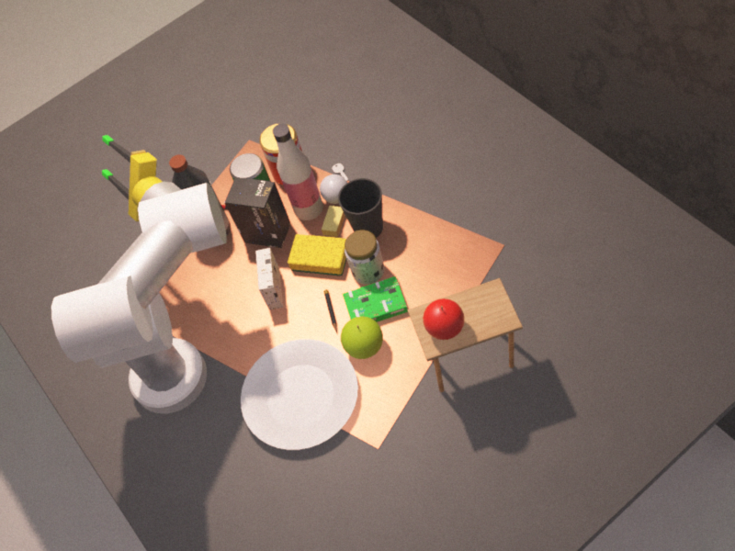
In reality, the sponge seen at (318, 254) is 7cm wide.
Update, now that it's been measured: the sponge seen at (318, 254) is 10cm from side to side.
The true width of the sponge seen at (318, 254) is 10cm.
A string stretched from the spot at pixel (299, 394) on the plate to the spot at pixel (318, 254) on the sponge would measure 37cm.
